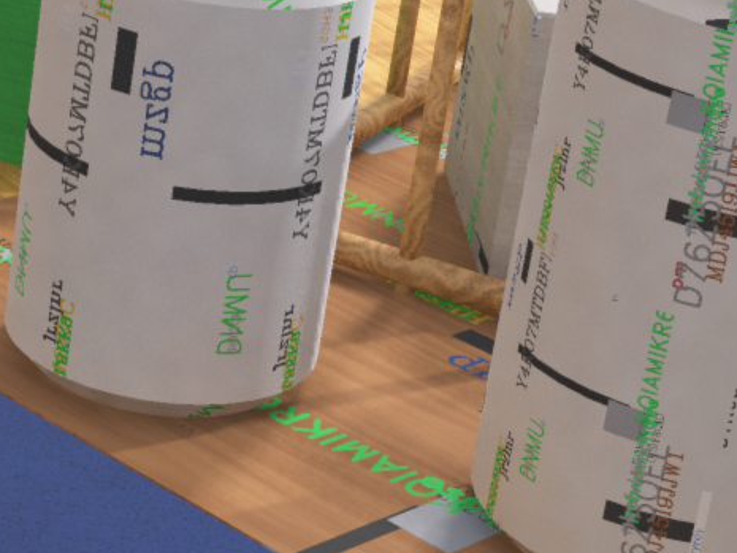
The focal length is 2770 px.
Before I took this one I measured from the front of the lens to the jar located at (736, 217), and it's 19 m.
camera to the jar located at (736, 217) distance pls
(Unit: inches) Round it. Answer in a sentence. That 19 m doesn't fit this picture. I'd estimate 19 inches.
